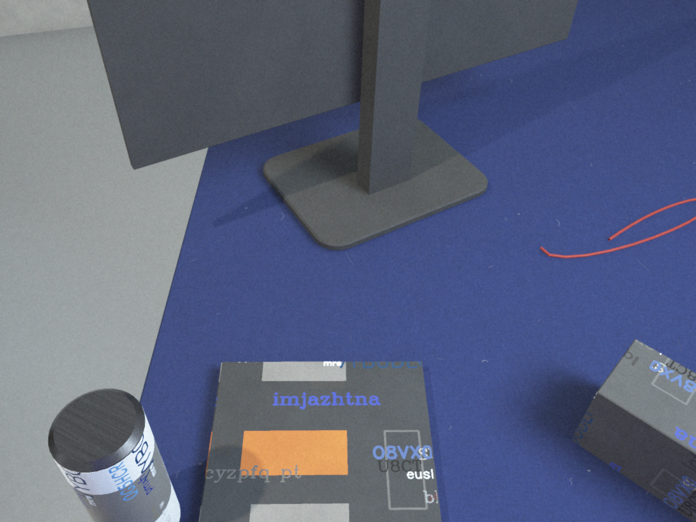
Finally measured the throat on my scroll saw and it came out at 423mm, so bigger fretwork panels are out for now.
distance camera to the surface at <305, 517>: 450mm
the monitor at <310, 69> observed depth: 590mm
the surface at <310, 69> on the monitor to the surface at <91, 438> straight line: 376mm
